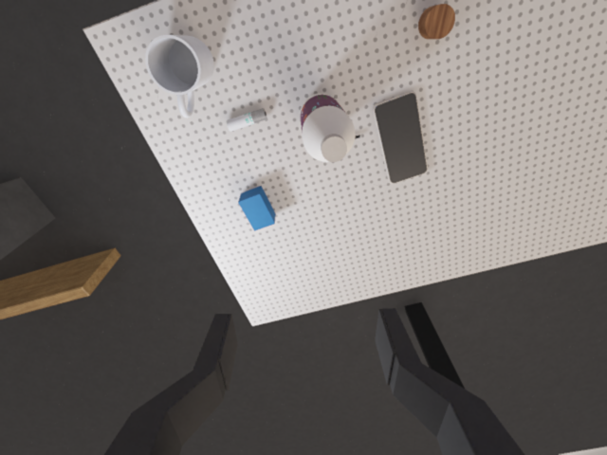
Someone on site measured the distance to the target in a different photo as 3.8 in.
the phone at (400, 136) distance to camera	21 in
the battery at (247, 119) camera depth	19 in
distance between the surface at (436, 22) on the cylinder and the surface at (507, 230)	18 in
